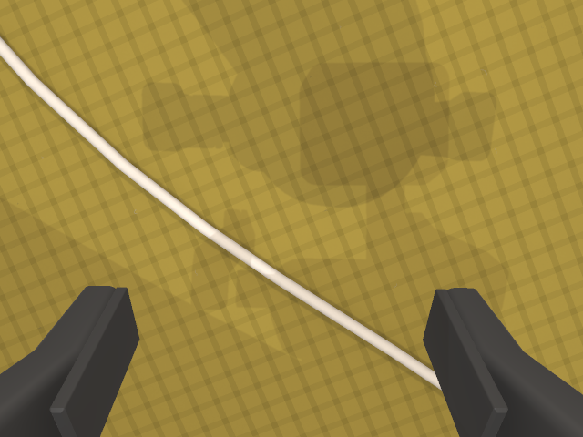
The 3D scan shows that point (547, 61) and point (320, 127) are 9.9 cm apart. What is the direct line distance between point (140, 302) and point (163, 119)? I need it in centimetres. 8.3
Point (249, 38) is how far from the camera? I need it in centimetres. 17.2
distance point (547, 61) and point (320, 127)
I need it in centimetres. 9.9
